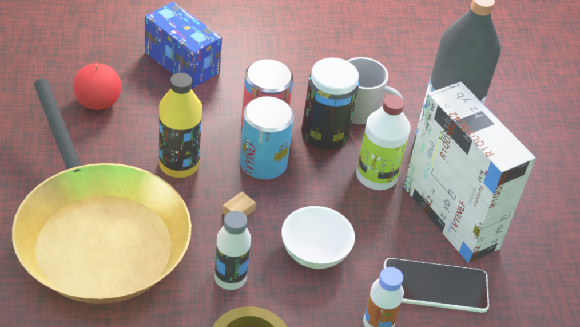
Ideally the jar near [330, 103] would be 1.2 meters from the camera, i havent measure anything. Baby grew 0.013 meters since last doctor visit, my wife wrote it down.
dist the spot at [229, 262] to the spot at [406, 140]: 0.3 meters
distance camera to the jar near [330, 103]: 1.5 meters
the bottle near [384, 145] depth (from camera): 1.5 meters
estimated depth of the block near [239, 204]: 1.5 meters
